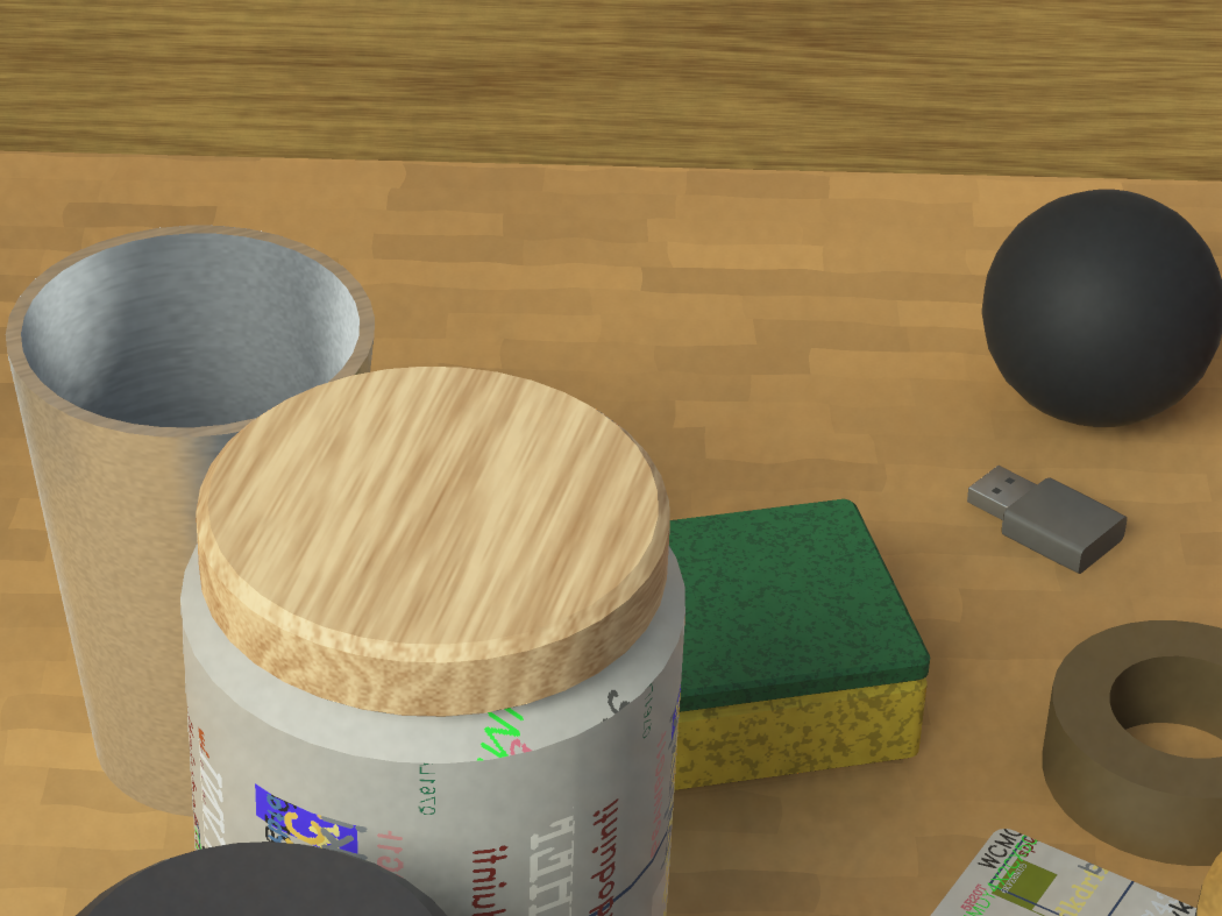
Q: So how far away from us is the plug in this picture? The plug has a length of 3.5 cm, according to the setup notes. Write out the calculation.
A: True size = 3.5 cm, as given
Opposite edges: (977, 481), (1110, 548)
Apparent size = sqrt((1110 - 977)^2 + (548 - 481)^2) = 149 px
Focal length ≈ 3250 px
Distance from the camera = focal length * true size / apparent size = 3250 * 3.5 / 149 = 76.3 cm
